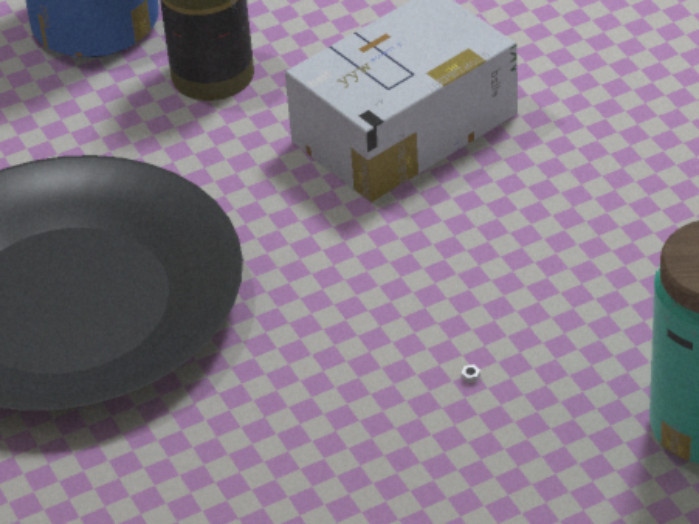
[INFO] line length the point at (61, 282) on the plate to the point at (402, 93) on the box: 0.24 m
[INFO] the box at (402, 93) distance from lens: 1.57 m
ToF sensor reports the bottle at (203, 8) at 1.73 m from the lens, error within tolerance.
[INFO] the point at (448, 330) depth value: 1.61 m
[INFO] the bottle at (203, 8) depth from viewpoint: 1.73 m
